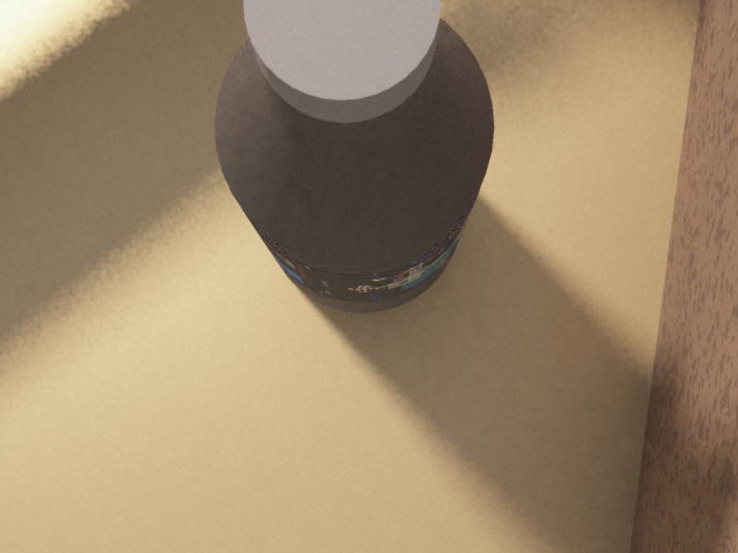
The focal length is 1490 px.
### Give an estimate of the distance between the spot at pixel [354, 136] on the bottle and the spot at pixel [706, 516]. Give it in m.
0.149

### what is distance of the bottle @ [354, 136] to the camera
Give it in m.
0.255

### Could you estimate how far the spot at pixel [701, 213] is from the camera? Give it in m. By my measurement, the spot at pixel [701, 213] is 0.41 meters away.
0.41

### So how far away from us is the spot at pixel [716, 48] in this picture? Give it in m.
0.424

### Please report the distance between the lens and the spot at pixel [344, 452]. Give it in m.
0.45

